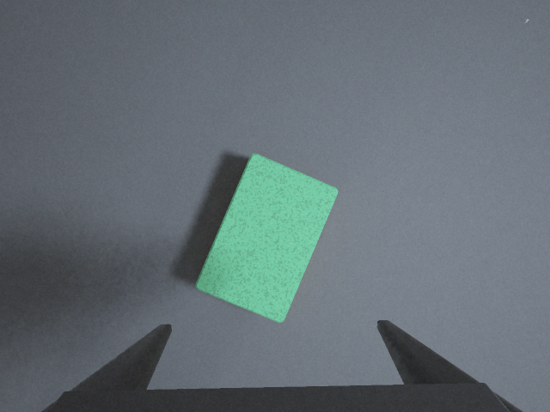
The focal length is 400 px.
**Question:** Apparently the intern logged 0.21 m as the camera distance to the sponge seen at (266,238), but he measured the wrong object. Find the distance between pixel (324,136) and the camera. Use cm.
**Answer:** 26.7 cm

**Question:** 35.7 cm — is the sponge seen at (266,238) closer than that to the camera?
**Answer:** yes

